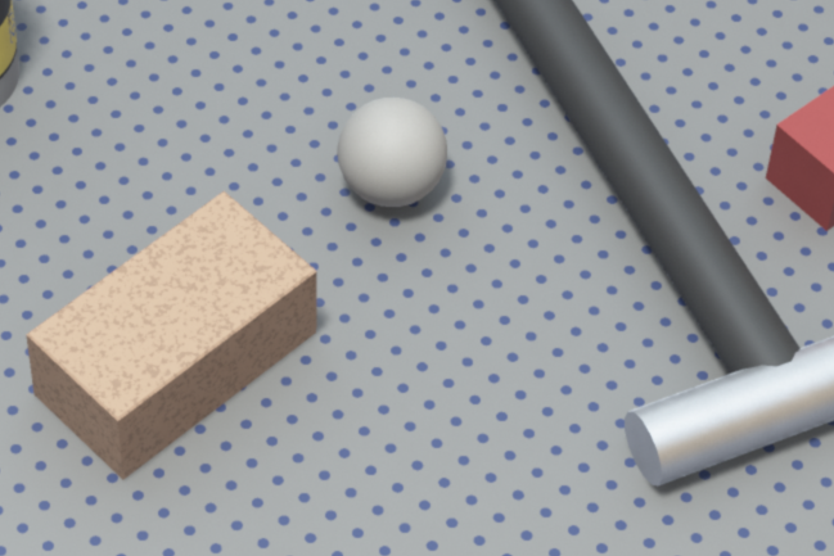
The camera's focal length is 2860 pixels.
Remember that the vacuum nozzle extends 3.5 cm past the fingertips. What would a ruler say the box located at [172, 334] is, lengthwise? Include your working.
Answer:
Distance from the camera ≈ 98.8 cm
Edges: (59, 419), (286, 245)
Size in the image = √((286 − 59)² + (419 − 245)²) = 286 px
True size = distance from the camera × size in the image / focal length = 98.8 × 286 / 2860 = 9.9 cm
